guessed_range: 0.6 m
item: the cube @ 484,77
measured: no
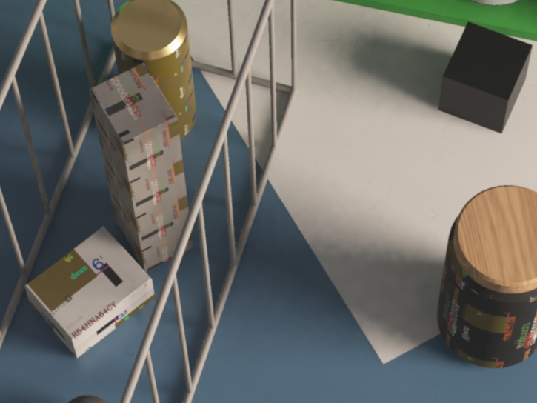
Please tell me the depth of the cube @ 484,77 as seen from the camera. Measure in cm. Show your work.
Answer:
Actual span ~ 5.8 cm
Opposite edges: (448, 63), (520, 90)
Span in the image = sqrt((520 - 448)**2 + (90 - 63)**2) = 77 px
Focal length ~ 1900 px
Distance from the camera = focal length * actual span / span in the image = 1900 * 5.8 / 77 = 143.1 cm
